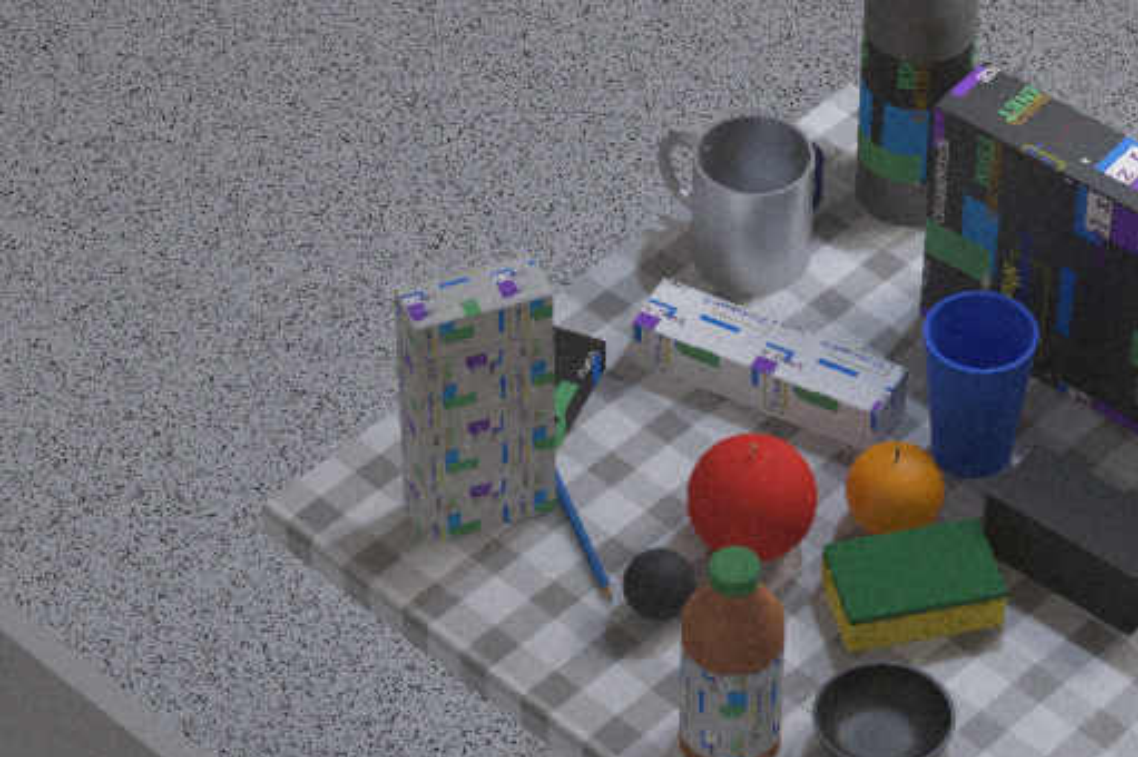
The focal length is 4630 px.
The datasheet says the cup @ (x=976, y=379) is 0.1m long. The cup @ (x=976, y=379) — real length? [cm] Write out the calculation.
Physical size = 10.0 cm (from the question)
There's nothing to calculate: the length is 10.0 cm.
